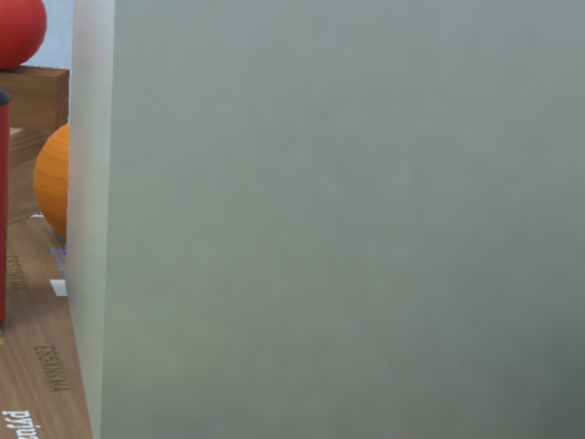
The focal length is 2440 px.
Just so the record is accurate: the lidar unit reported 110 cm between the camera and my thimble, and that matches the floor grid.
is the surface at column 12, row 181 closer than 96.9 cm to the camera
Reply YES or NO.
NO

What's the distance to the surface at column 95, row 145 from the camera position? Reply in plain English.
The depth of the surface at column 95, row 145 is 109.2 cm.

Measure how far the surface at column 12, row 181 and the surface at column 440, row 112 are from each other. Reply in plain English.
A string stretched from the surface at column 12, row 181 to the surface at column 440, row 112 would measure 47.7 cm.

